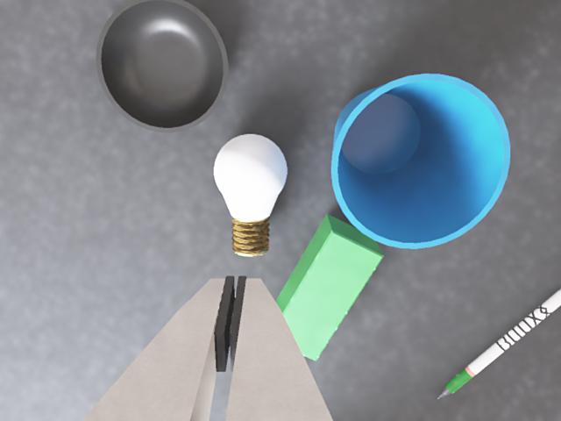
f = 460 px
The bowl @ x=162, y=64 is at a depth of 29.6 cm.
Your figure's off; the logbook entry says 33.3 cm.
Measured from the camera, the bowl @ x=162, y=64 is 33.3 cm away.
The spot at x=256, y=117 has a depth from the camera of 35 cm.
